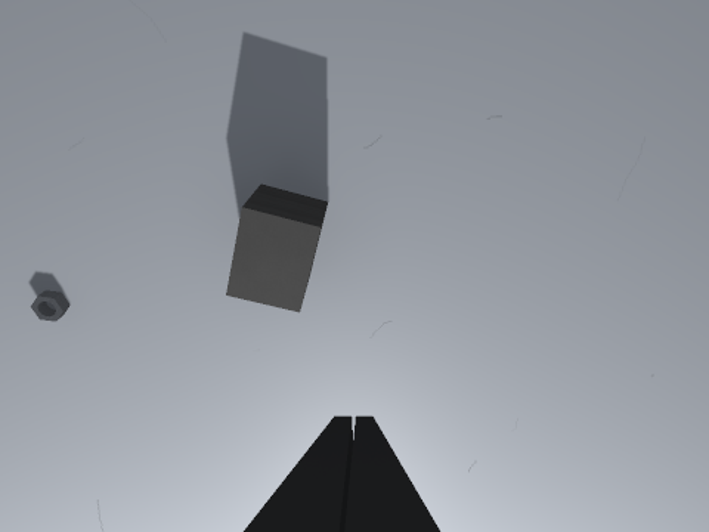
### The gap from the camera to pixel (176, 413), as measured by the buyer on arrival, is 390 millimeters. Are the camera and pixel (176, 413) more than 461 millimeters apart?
no

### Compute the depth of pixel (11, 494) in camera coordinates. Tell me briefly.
427 millimeters.

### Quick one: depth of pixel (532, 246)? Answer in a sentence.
That's 327 millimeters.

